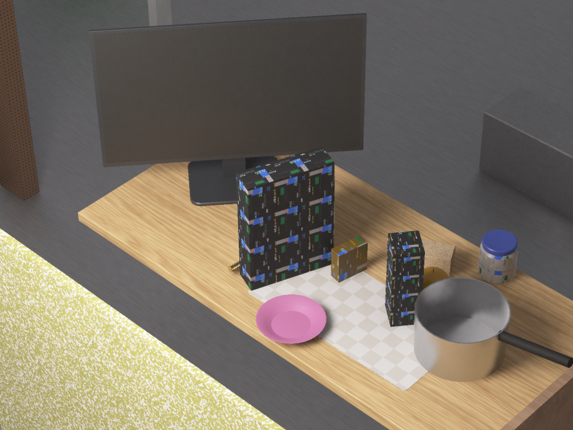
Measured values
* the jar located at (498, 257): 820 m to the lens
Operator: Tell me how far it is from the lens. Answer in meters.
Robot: Roughly 3.53 m. The 820 m figure must have the wrong number or unit.
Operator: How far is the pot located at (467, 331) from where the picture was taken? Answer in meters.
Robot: 3.47 m
